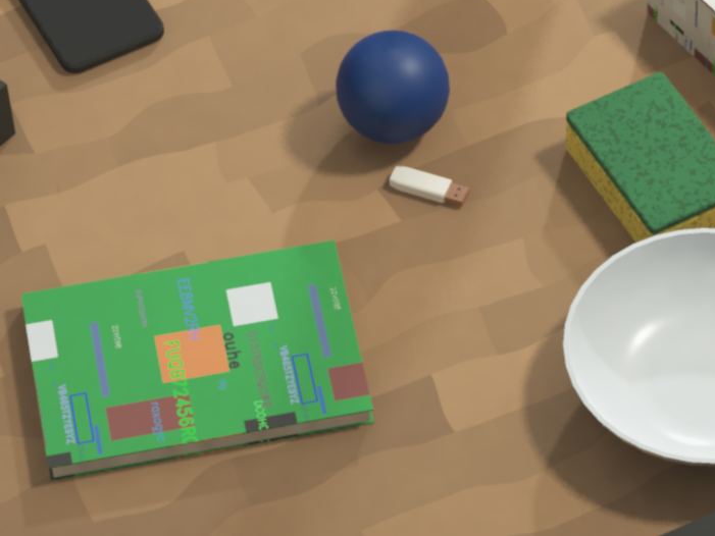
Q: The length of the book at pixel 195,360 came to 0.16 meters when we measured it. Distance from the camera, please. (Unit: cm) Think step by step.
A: Actual span ≈ 16.0 cm (given)
Edges: (36, 387), (354, 330)
Span in pixels = √((354 − 36)² + (387 − 330)²) = 323 px
Focal length ≈ 3720 px
Depth = focal length × actual span ÷ span in pixels = 3720 × 16.0 ÷ 323 = 184.3 cm
